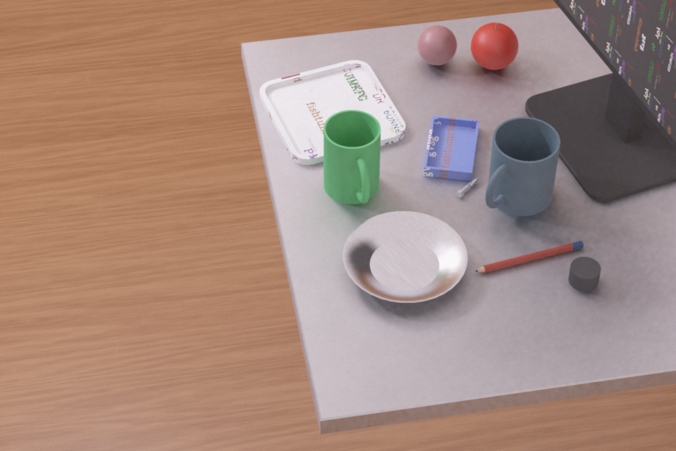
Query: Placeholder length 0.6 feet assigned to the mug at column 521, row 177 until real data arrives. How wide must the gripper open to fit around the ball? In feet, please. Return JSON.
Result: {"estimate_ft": 0.2}
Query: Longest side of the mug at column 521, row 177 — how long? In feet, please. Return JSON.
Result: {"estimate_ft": 0.4}
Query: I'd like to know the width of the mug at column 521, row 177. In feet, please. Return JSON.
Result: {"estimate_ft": 0.3}
